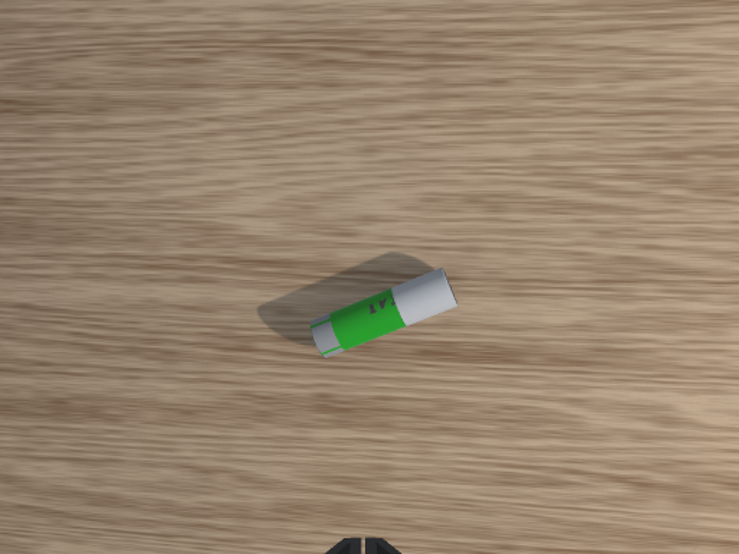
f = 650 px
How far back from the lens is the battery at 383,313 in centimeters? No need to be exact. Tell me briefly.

Estimated at 22 cm.

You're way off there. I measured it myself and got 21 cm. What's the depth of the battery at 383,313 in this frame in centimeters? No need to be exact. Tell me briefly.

I'll go with the given 21 cm.

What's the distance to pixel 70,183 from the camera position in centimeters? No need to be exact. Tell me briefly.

It's 24 cm away.

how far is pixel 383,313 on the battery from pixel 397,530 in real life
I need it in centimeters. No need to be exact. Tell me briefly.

Straight line: 8 cm.

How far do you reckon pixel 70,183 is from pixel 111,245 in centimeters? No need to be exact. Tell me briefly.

Straight line: 3 cm.

